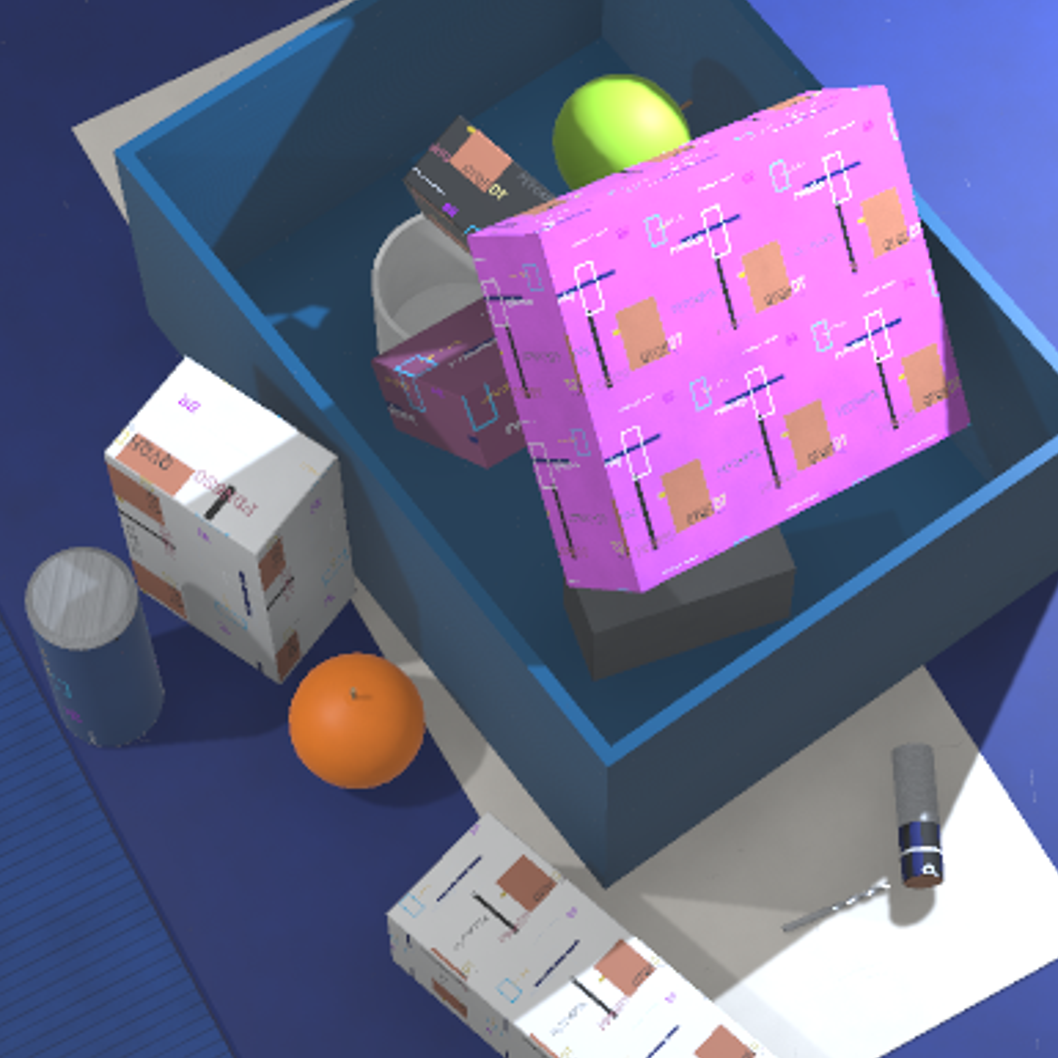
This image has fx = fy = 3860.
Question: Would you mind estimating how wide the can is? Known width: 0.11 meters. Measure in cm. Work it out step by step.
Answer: True size: about 11.0 cm, as given
There's nothing to calculate: the width is 11.0 cm.
